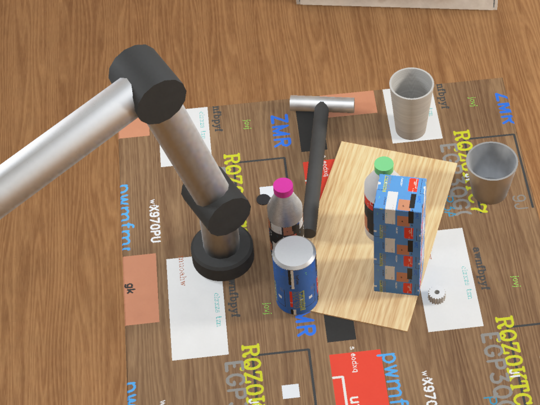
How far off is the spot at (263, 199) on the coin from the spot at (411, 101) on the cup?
approximately 29 cm
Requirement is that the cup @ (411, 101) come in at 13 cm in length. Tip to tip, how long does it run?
approximately 12 cm
